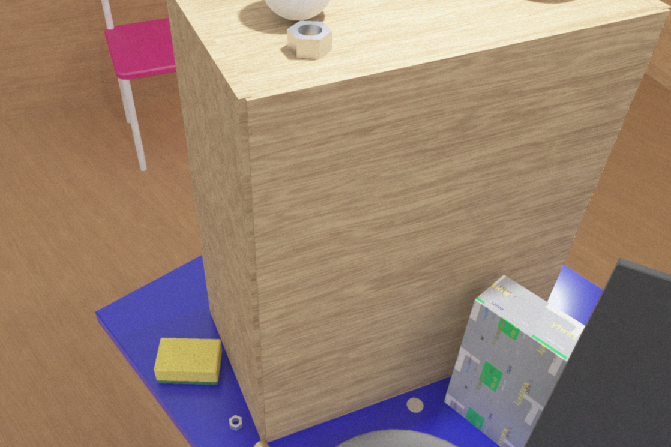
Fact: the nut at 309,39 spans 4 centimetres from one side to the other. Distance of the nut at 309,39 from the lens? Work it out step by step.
Actual span: about 4.0 cm (as stated)
Opposite edges: (287, 40), (332, 40)
Span in the image = 332 - 287 = 45 px
Focal length: about 640 px
Depth = focal length * actual span / span in the image = 640 * 4.0 / 45 = 56.9 cm
